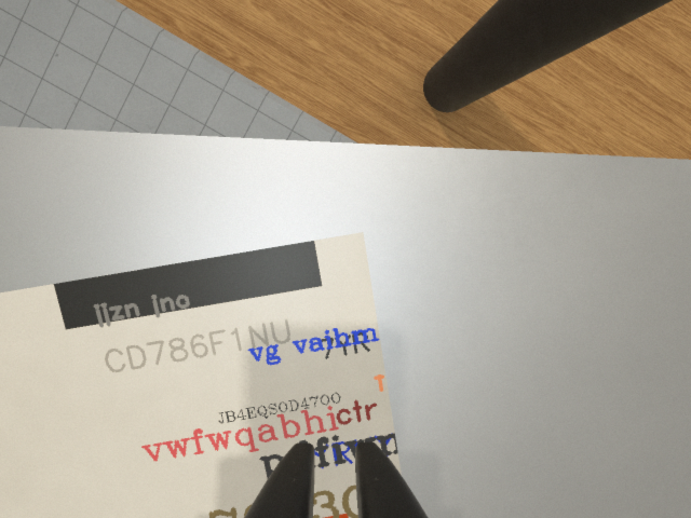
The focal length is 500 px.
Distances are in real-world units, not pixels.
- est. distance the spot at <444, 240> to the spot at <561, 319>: 49 millimetres
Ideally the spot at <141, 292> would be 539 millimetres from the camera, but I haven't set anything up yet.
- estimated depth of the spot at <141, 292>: 159 millimetres
